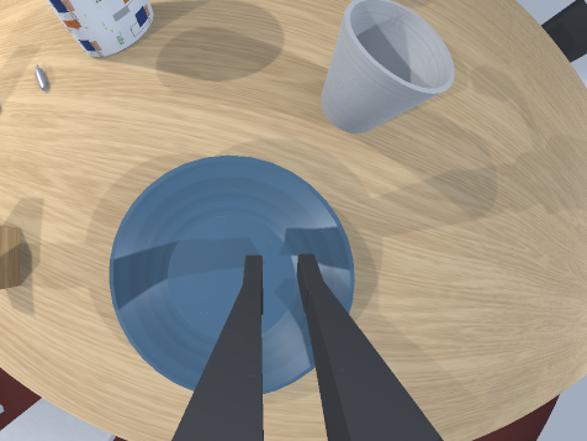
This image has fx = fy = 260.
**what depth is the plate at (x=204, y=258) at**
Close to 15.6 cm.

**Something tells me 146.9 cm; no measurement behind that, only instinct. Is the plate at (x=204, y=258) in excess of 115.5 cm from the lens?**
No.

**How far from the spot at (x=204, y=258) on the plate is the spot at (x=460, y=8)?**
I'd say 48.3 cm.

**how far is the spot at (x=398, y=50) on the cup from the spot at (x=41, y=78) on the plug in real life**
That's roughly 30.2 cm.

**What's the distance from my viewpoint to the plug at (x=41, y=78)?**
It's about 13 cm away.

